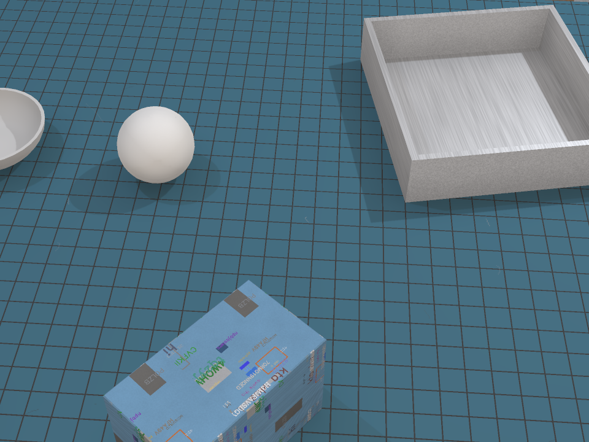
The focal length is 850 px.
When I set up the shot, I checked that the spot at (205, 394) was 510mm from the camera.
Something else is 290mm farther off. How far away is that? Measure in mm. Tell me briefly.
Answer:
Going by the figure you gave, it's 800mm.
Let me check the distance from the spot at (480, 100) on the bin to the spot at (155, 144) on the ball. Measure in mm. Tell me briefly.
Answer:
327mm
